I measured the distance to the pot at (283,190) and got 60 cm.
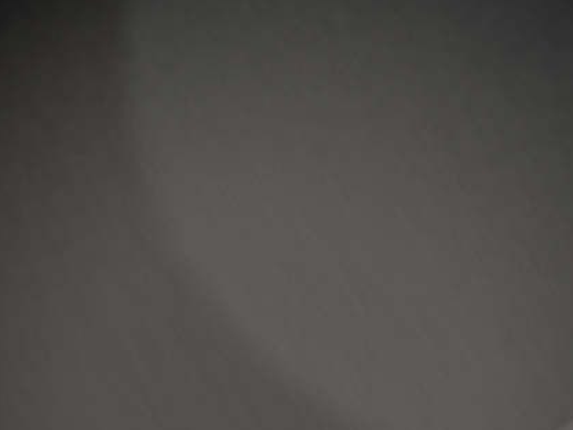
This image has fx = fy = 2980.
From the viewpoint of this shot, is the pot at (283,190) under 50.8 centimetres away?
Nope

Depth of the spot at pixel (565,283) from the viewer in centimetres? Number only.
59.2

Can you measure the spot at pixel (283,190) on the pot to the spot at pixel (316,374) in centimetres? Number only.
3.9

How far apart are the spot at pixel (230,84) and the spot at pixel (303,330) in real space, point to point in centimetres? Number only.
5.4

